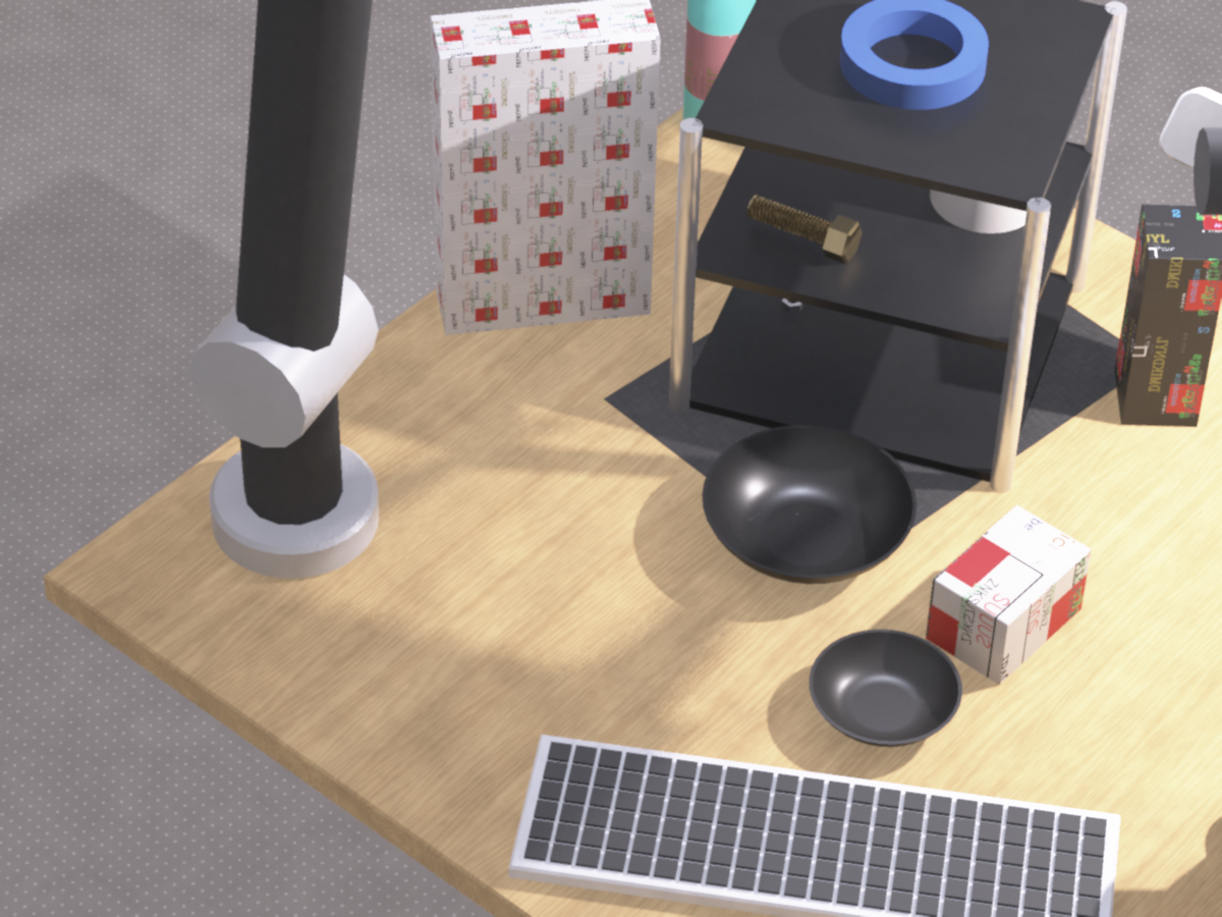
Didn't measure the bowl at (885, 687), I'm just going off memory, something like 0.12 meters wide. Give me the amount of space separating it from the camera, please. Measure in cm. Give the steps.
Physical size ≈ 11.6 cm
Edge pixels: (809, 687), (961, 687)
Size in the image = 961 - 809 = 152 px
Focal length ≈ 3470 px
Depth = focal length · physical size / size in the image = 3470 · 11.6 / 152 = 264.8 cm
